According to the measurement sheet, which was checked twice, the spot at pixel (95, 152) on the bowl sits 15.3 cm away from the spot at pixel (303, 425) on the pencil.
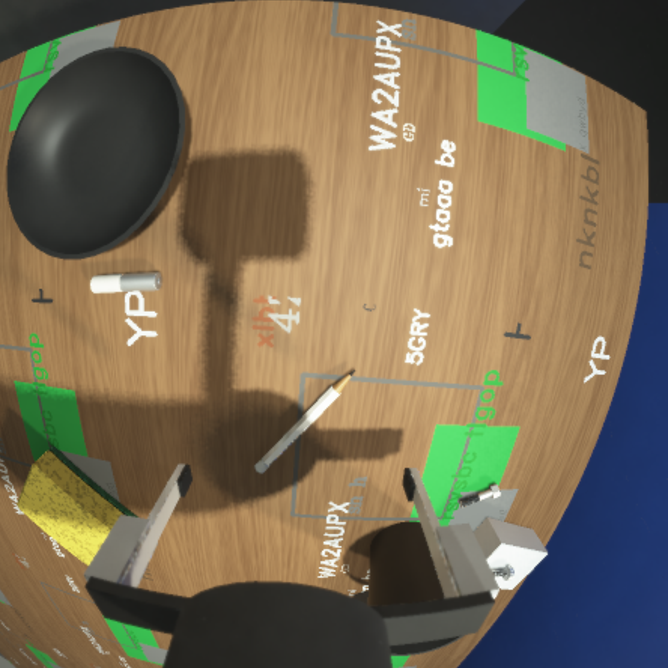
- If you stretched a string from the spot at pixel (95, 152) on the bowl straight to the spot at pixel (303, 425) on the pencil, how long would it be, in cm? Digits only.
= 15.3
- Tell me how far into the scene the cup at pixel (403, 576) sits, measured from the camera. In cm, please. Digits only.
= 13.4
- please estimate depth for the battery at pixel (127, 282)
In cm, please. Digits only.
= 13
